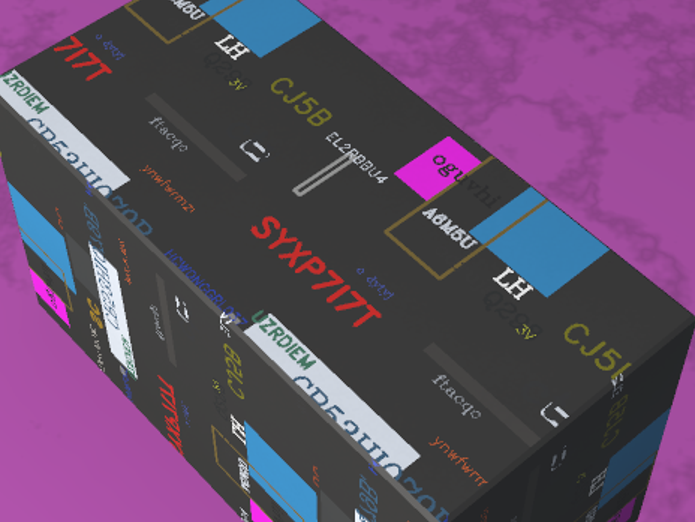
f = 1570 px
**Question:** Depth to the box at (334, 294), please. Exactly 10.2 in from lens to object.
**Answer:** 10.2 in.

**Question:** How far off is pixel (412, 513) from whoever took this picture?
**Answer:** The camera is 9.4 in from pixel (412, 513).

